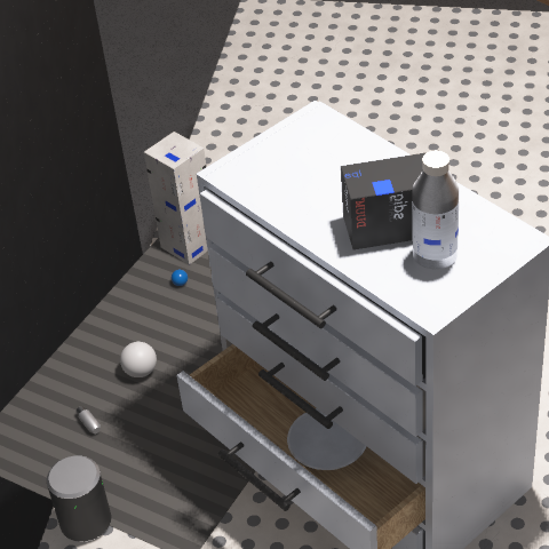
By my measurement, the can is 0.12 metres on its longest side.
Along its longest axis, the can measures 0.12 metres.
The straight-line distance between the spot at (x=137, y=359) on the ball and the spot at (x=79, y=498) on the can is 0.3 metres.
